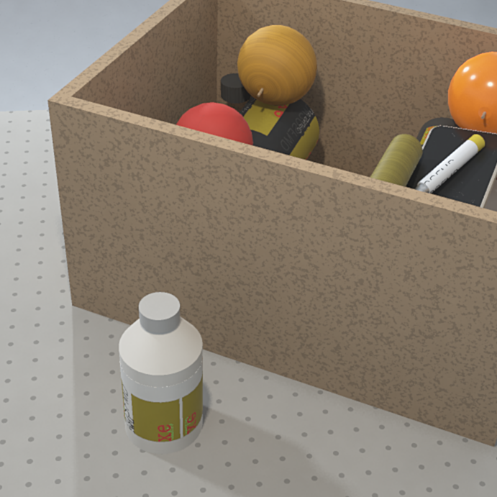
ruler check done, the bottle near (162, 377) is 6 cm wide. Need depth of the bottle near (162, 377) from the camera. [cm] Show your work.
Real size ≈ 6.0 cm, as given
Endpoints: (121, 372), (202, 372)
Apparent size = 202 − 121 = 81 px
Focal length ≈ 940 px
Distance from the camera = focal length × real size / apparent size = 940 × 6.0 / 81 = 69.6 cm
